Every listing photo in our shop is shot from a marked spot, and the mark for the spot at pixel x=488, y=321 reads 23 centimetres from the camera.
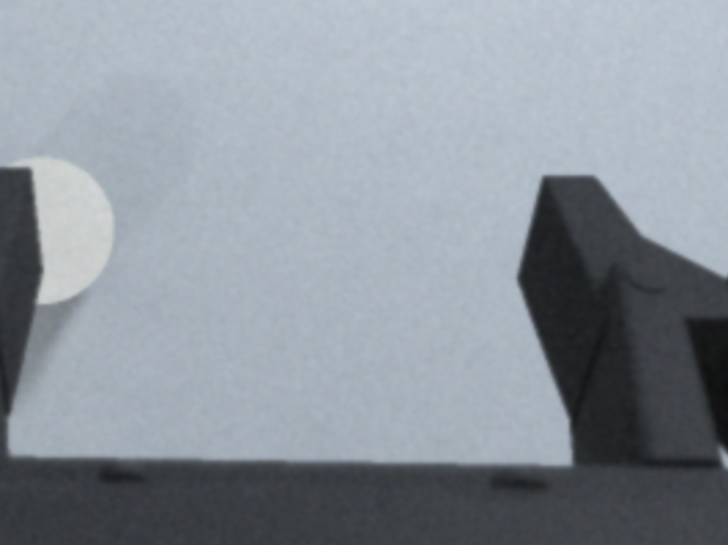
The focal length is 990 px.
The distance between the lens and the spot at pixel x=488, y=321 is 23 centimetres.
